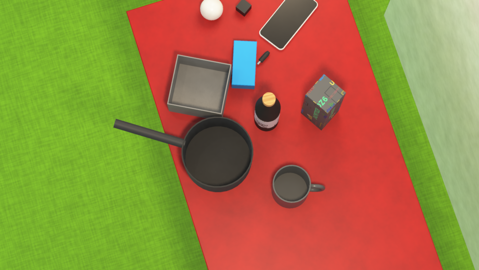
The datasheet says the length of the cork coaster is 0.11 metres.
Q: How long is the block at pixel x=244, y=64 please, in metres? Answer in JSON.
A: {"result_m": 0.12}
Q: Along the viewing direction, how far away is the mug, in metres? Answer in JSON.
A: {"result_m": 2.88}
